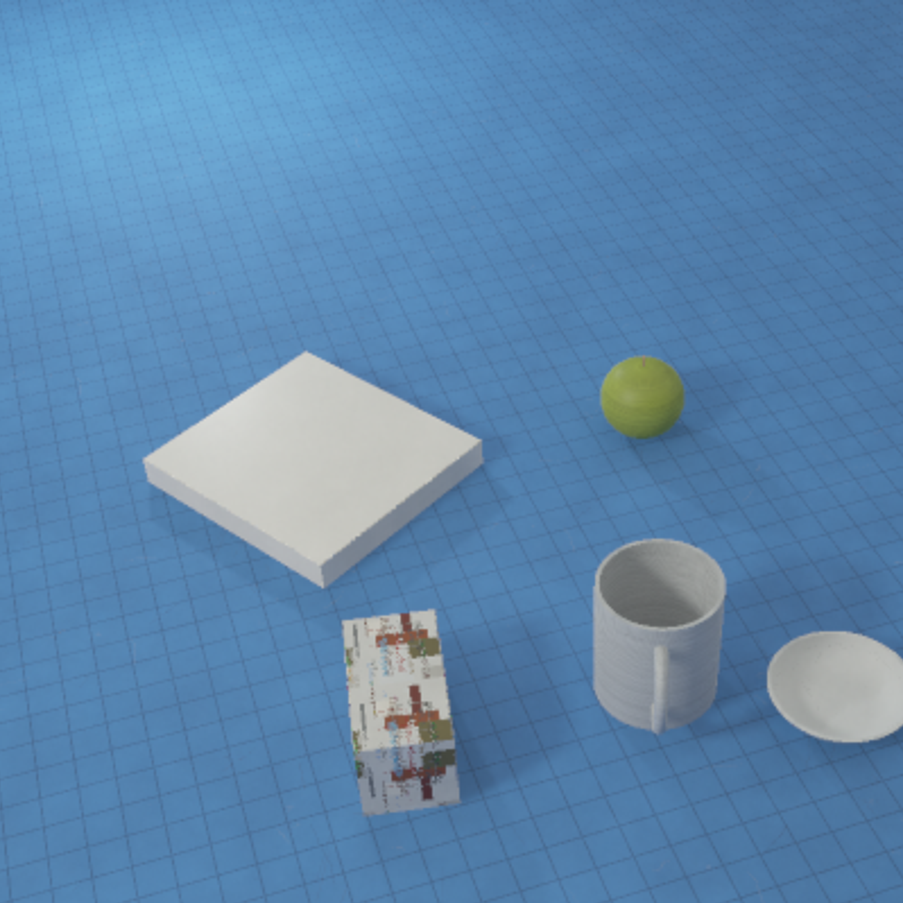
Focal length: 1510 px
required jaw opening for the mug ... 0.085 m
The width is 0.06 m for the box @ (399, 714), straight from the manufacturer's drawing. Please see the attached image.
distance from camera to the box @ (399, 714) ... 0.932 m
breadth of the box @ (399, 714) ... 0.06 m
